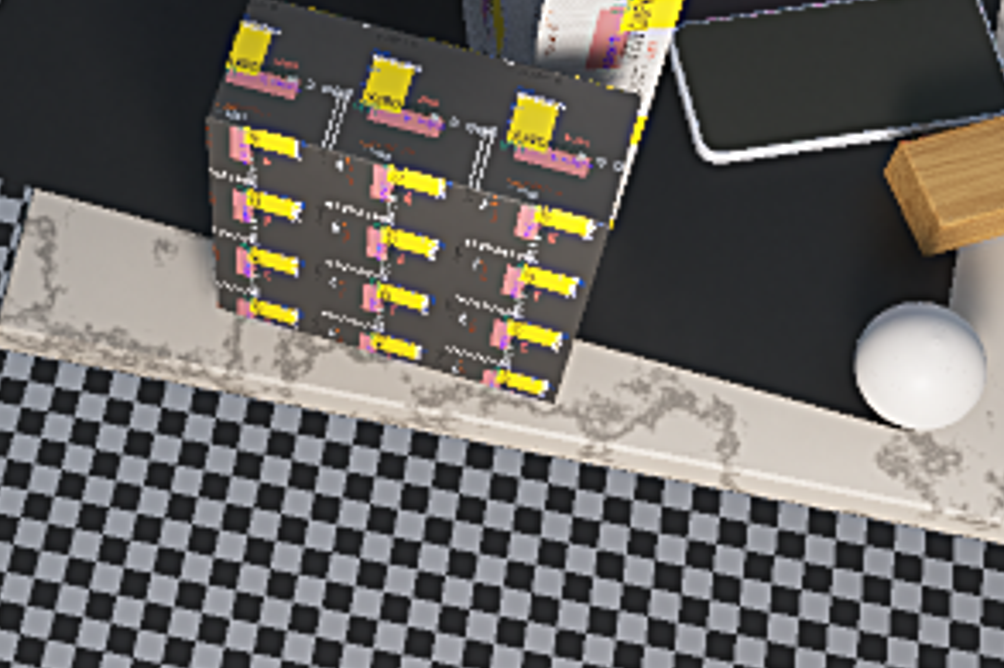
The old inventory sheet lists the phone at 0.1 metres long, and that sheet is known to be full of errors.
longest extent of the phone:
0.157 metres
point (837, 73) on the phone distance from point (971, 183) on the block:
0.09 metres
